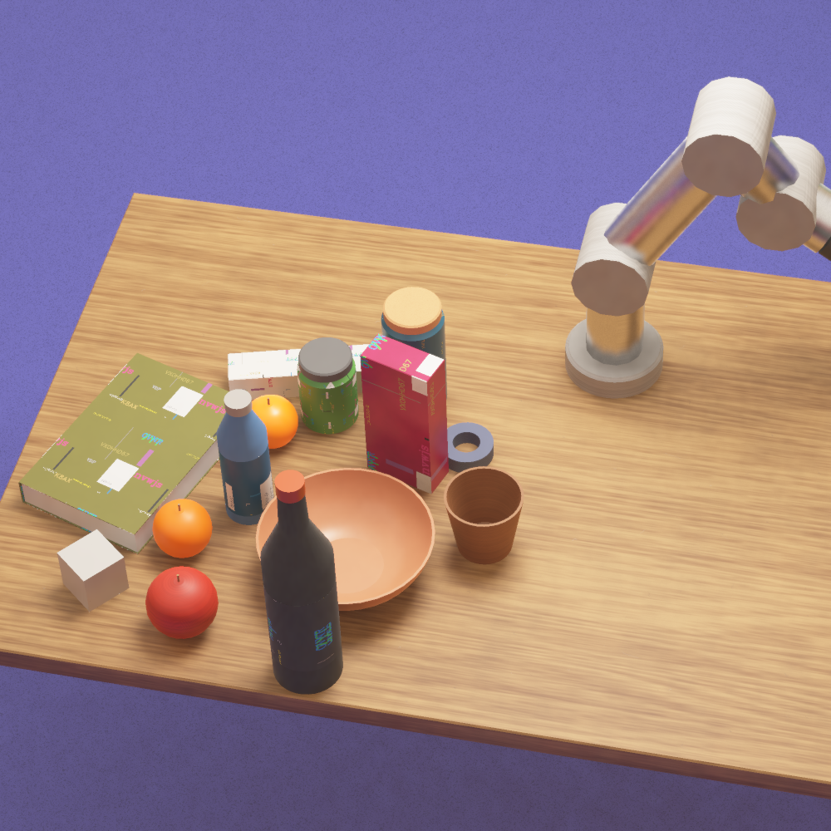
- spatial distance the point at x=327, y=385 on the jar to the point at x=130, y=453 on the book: 24 cm
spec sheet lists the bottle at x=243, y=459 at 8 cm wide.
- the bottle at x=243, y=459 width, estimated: 8 cm
